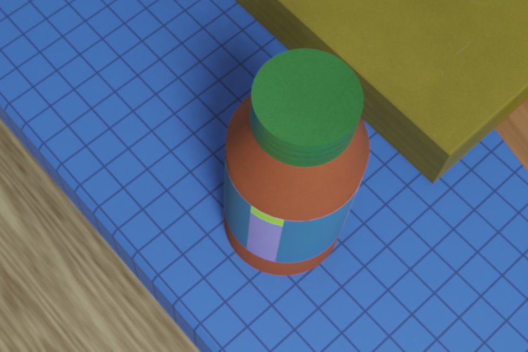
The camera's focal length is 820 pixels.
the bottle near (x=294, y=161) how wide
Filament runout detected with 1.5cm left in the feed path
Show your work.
Depth: about 24.1 cm
Edges: (226, 134), (358, 187)
Size in the image = sqrt((358 - 226)^2 + (187 - 134)^2) = 142 px
Actual size = depth * size in the image / focal length = 24.1 * 142 / 820 = 4.2 cm
